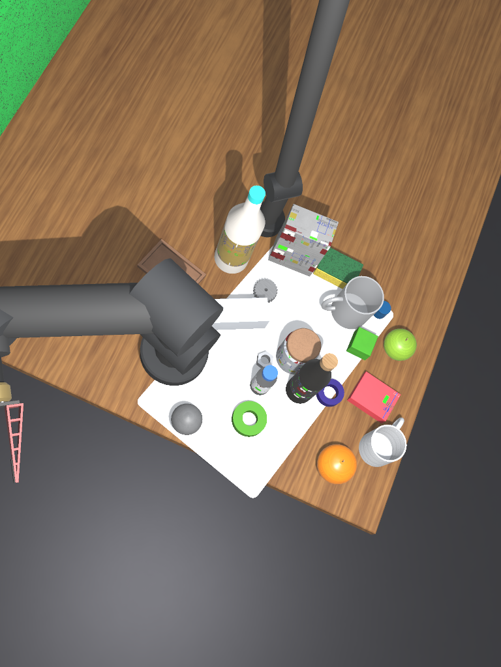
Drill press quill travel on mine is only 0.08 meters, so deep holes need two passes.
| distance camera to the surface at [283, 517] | 2.39 meters. |
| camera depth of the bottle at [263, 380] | 1.48 meters. |
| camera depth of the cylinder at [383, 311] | 1.64 meters. |
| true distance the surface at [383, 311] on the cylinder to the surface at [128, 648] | 1.29 meters. |
